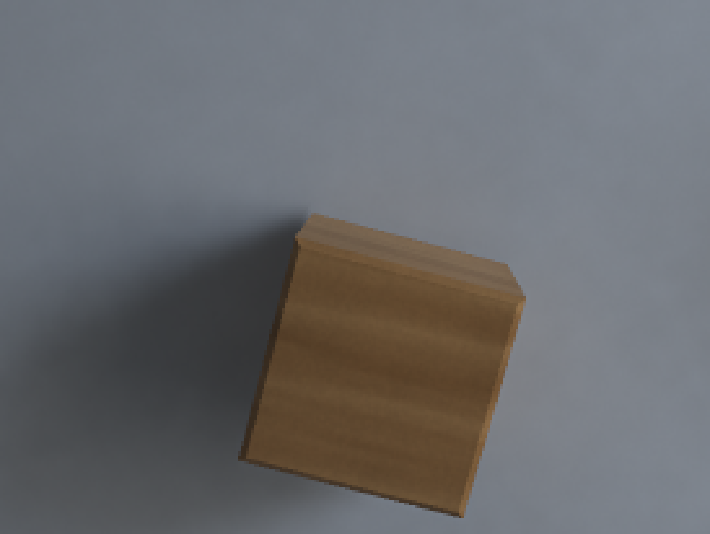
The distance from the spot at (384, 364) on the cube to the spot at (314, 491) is 0.05 meters.
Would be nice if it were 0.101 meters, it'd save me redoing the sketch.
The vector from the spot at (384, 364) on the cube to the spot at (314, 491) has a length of 0.05 meters.
